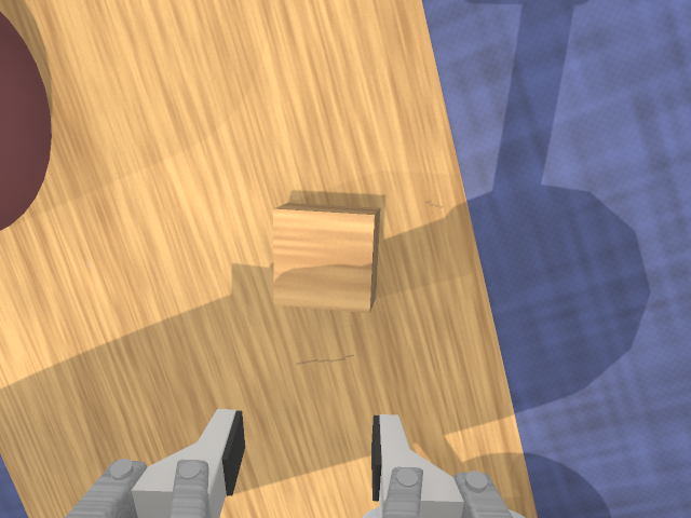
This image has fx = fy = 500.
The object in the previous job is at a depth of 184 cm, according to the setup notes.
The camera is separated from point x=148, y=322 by 21 cm.
